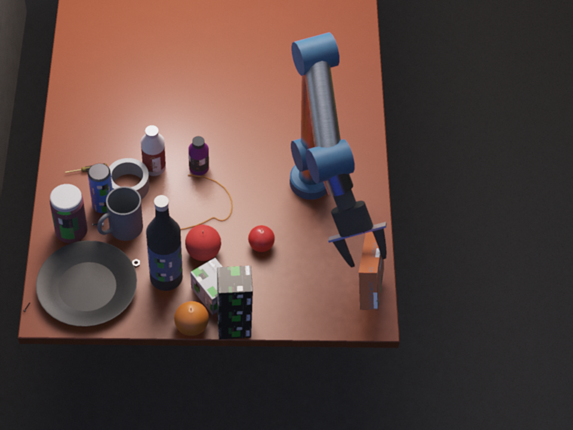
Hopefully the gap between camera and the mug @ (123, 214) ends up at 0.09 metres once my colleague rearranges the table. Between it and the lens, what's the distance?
around 3.01 metres

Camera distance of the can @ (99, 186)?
around 3.04 metres

